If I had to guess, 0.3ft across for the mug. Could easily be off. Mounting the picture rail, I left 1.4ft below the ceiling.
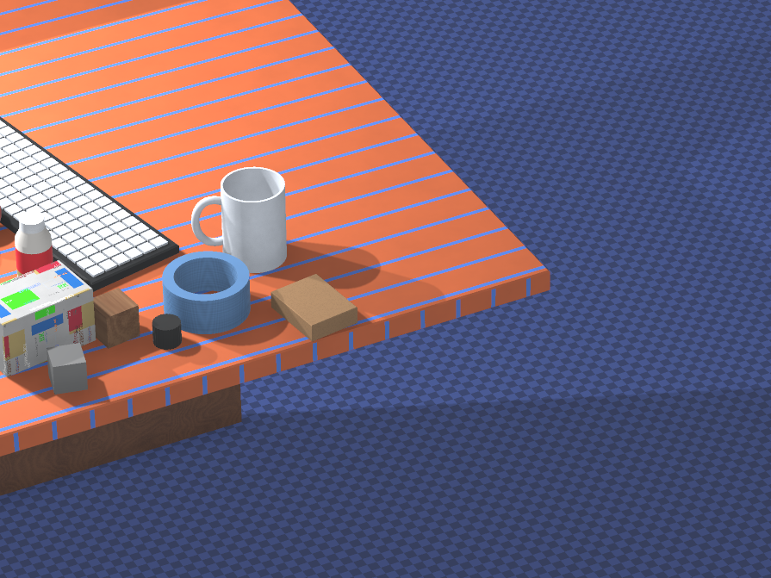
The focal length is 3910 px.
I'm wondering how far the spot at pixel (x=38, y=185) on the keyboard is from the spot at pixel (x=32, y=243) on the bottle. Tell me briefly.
Close to 0.7ft.

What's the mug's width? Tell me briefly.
The mug: about 0.4ft.

